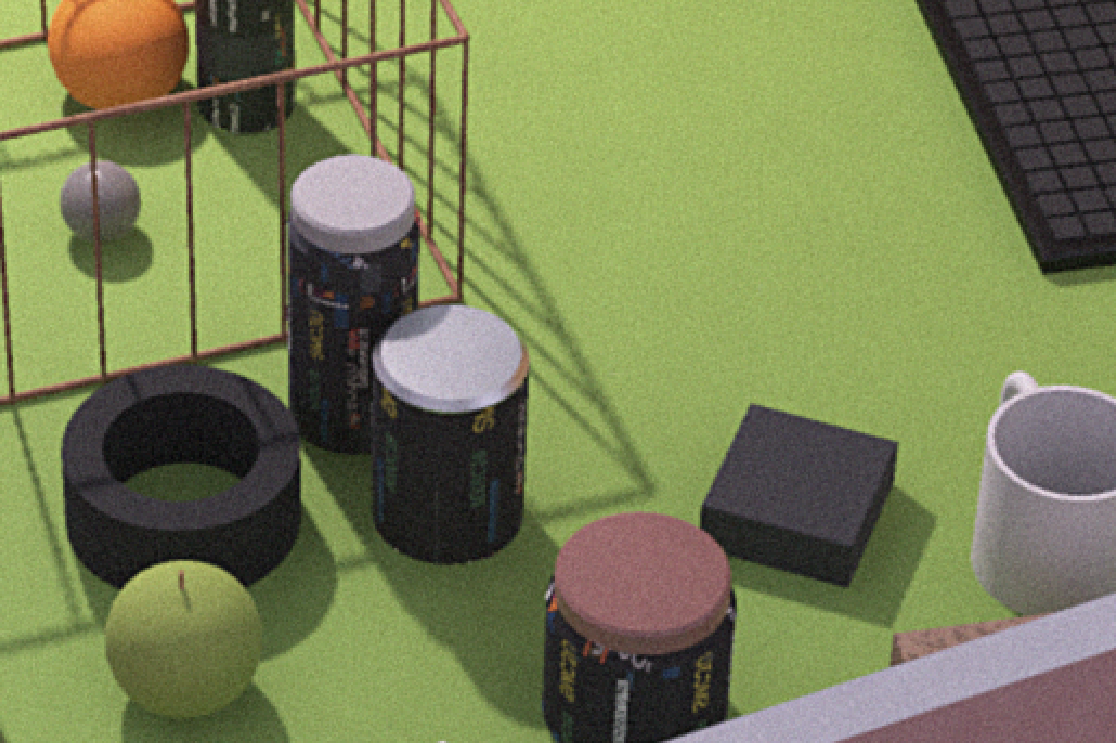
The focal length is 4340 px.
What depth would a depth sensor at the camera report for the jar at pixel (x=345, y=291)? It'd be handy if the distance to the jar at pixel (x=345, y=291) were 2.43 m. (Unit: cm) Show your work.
Real size ≈ 6.2 cm
Opposite edges: (289, 305), (417, 305)
Size in pixels = 417 − 289 = 128 px
Depth = focal length × real size ÷ size in pixels = 4340 × 6.2 ÷ 128 = 210.2 cm
